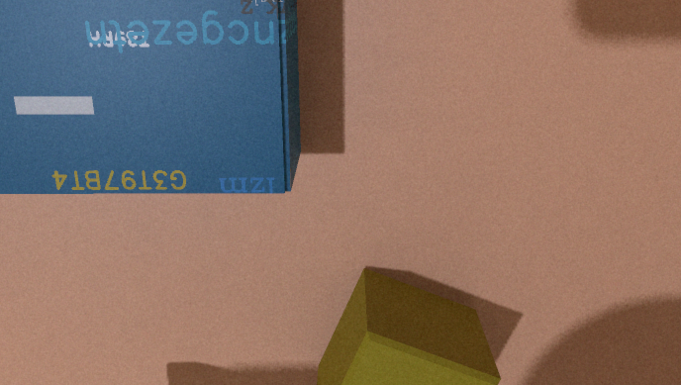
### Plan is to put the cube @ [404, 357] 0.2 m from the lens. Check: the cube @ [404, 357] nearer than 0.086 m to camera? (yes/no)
No

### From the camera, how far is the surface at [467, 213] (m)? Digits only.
0.142

